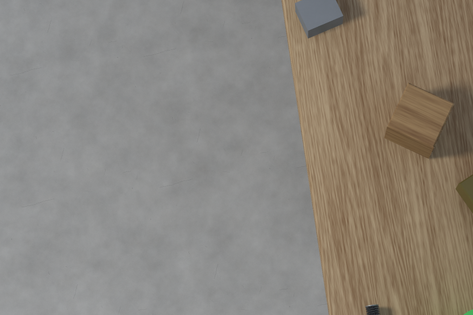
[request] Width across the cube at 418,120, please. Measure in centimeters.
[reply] 4.2 cm.
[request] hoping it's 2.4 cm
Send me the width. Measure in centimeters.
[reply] 4.2 cm.
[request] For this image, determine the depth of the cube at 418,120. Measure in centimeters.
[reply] 101.8 cm.
